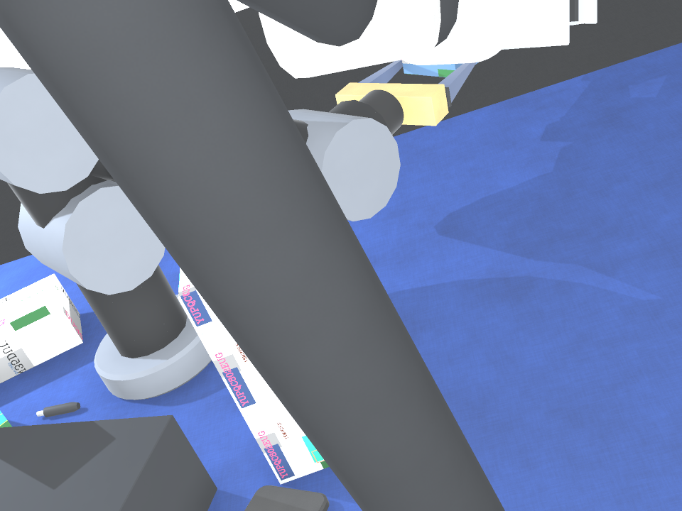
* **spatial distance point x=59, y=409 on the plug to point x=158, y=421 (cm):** 26
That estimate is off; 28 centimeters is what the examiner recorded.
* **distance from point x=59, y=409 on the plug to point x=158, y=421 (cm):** 28
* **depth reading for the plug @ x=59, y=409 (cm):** 95
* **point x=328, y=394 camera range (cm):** 31
